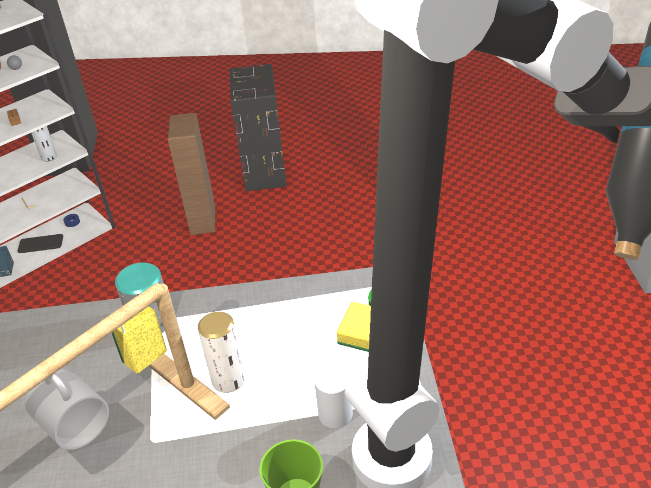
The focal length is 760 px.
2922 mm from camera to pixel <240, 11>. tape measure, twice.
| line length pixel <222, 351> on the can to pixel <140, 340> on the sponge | 100 mm. |
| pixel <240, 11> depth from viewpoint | 2922 mm. |
